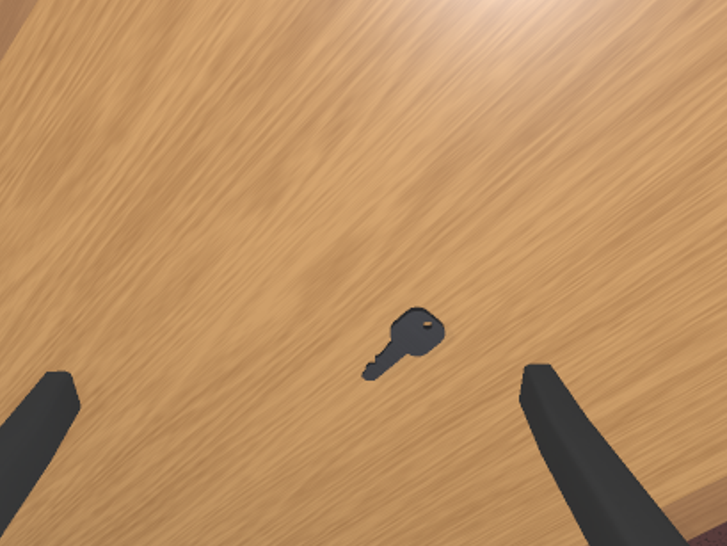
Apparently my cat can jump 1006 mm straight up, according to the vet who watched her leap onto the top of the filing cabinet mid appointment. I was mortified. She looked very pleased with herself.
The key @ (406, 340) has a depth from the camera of 250 mm.
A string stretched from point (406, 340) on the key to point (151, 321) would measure 109 mm.
